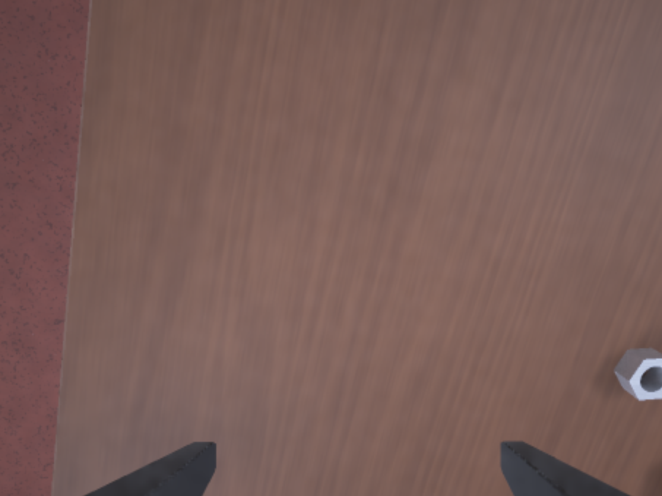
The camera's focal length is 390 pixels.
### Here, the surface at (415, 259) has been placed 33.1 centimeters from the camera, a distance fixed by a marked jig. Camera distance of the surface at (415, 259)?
It's 33.1 centimeters away.

